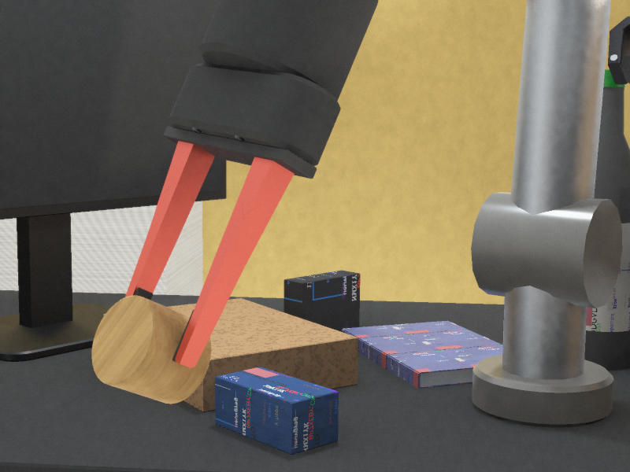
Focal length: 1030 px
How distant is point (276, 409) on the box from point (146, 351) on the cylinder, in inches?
about 13.1 inches
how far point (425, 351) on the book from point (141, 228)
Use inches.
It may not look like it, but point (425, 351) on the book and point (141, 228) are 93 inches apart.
93 inches
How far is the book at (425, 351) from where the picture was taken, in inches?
about 41.4 inches
